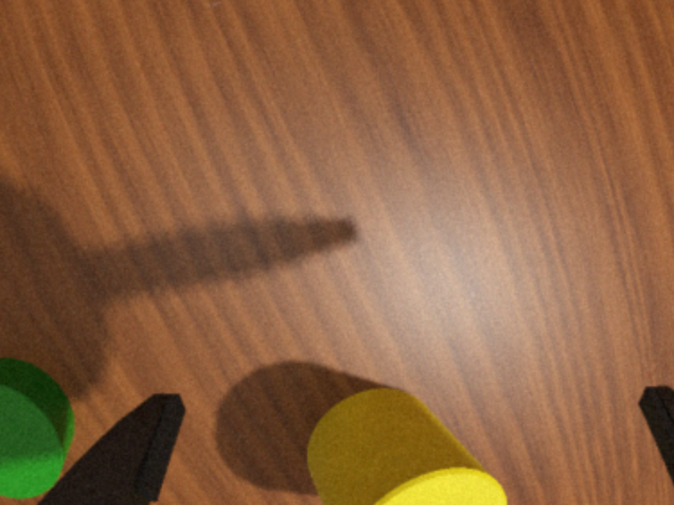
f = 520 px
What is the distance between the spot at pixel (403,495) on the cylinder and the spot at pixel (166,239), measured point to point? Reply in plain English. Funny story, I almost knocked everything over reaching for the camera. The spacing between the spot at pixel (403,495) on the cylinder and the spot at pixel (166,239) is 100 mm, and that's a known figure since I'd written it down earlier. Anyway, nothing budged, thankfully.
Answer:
The answer is 100 mm.
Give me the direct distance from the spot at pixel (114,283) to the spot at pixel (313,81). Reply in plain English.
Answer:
Straight line: 87 mm.
